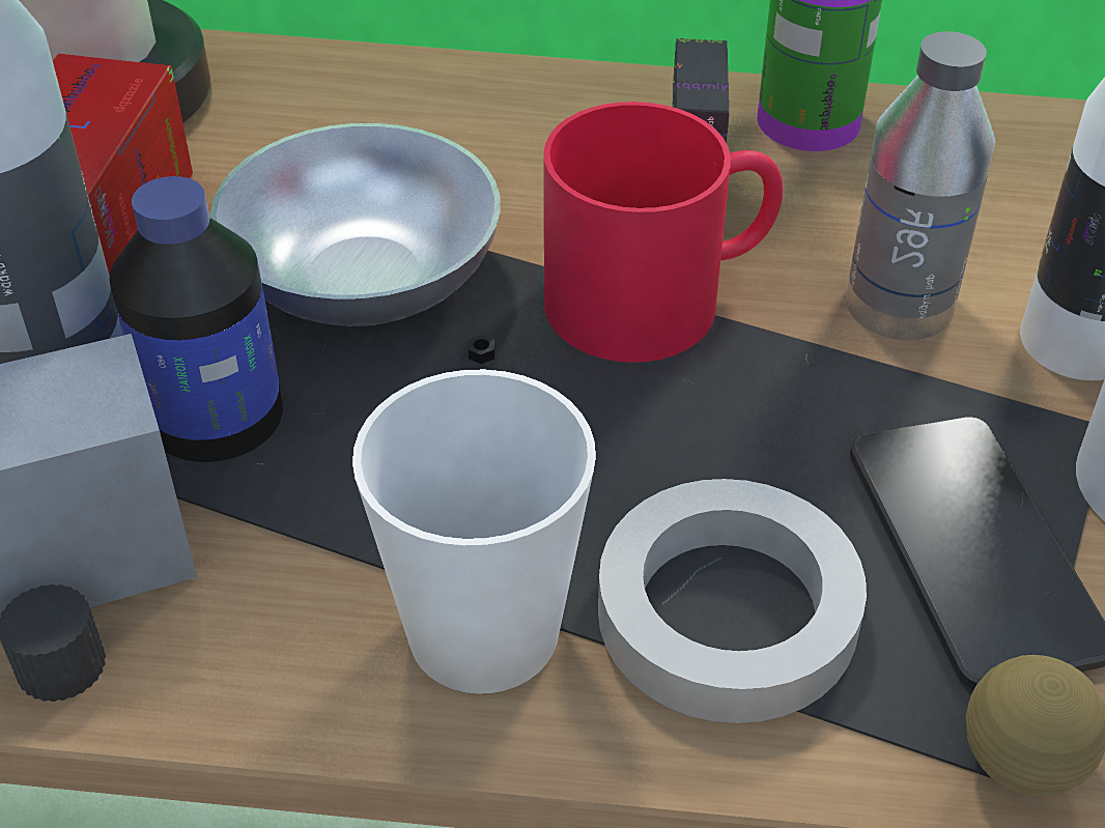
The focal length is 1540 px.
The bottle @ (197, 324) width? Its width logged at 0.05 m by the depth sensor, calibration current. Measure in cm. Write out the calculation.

True size = 5.0 cm, as given
Answer: 5.0 cm
